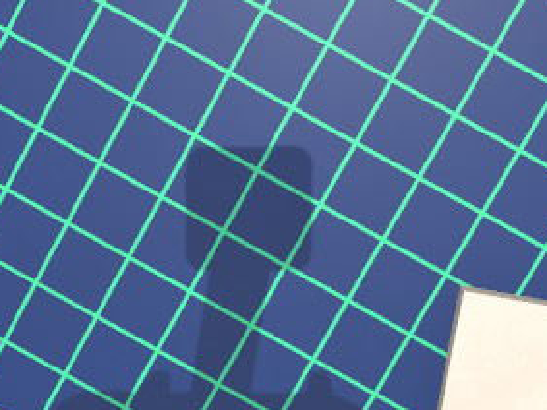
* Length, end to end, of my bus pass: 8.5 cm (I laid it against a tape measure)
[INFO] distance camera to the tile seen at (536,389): 22.9 cm
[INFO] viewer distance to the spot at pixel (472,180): 22.3 cm
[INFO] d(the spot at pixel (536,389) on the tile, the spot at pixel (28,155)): 15.4 cm
